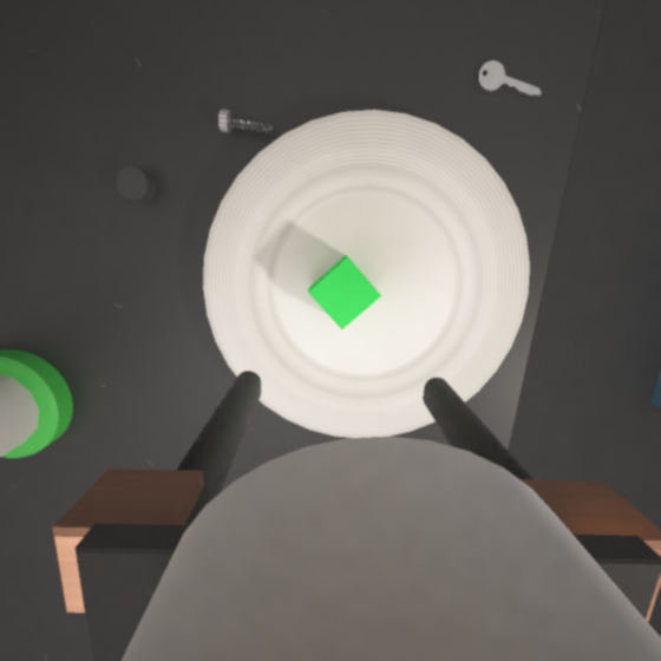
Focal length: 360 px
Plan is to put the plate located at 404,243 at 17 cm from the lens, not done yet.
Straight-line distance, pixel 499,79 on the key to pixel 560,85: 5 cm.
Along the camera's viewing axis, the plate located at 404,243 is 28 cm out.
